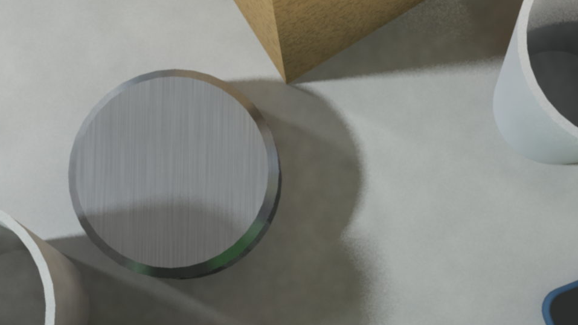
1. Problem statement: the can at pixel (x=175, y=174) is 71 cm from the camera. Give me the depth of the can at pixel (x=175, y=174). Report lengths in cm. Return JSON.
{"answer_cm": 71}
